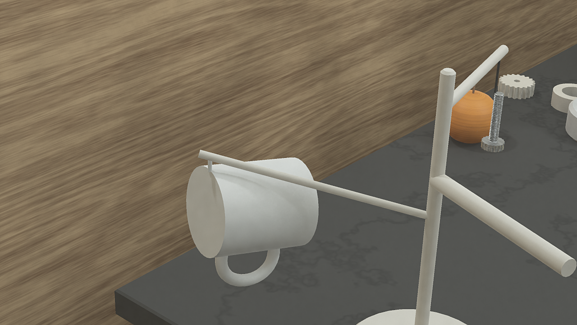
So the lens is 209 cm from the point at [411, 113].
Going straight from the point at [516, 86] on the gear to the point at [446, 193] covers 80 cm.
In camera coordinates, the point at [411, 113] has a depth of 209 cm.
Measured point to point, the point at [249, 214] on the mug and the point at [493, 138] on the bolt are 29 cm apart.
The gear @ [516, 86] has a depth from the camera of 176 cm.
